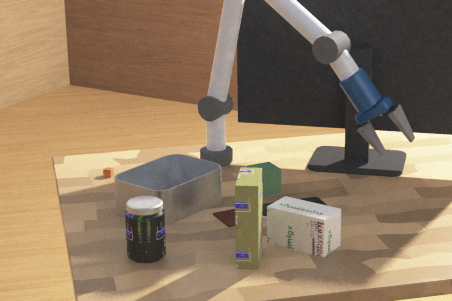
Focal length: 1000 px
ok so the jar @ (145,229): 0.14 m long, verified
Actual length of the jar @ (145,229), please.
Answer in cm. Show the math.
Physical span ≈ 14.0 cm, as given
There's nothing to calculate: the length is 14.0 cm.
